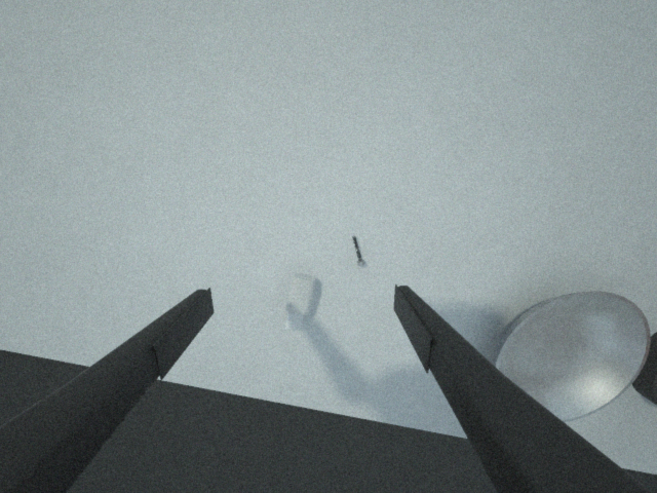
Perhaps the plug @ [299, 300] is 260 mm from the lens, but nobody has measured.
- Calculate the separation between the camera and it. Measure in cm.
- The depth at the plug @ [299, 300] is 18.7 cm.
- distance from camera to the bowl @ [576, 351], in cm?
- The camera sees the bowl @ [576, 351] at a depth of 22.3 cm.
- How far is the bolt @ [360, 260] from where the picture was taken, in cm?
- The z-distance from the camera to the bolt @ [360, 260] is 19.1 cm.
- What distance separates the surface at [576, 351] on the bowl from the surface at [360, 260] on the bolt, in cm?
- The 3D distance between the surface at [576, 351] on the bowl and the surface at [360, 260] on the bolt comes to 20.9 cm.
